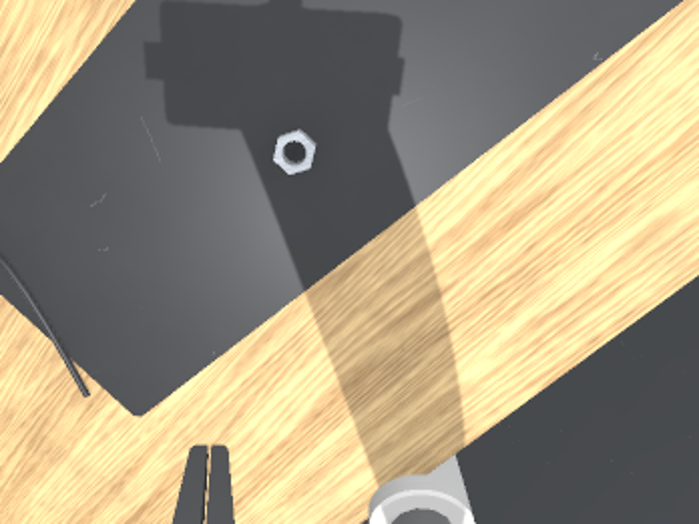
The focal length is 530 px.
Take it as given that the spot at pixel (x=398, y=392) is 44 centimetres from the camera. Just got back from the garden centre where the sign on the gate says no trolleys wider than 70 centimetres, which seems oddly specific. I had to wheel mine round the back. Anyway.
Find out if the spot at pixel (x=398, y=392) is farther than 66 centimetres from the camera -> no
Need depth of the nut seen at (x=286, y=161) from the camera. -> 36 centimetres
